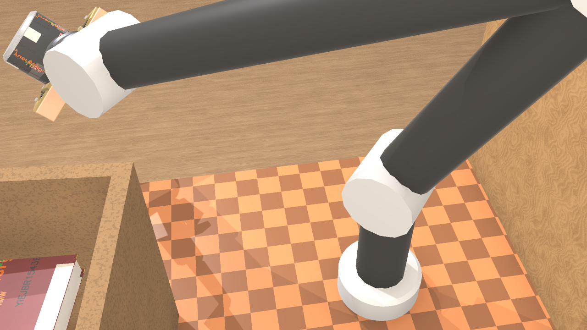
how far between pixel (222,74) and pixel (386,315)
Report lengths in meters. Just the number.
1.636
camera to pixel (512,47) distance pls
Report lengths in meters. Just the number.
0.335
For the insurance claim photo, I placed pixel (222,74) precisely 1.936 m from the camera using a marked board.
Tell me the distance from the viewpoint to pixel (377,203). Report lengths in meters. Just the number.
0.431
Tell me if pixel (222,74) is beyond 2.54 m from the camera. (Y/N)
N.
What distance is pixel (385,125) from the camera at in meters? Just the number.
1.742
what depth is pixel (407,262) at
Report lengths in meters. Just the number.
0.541
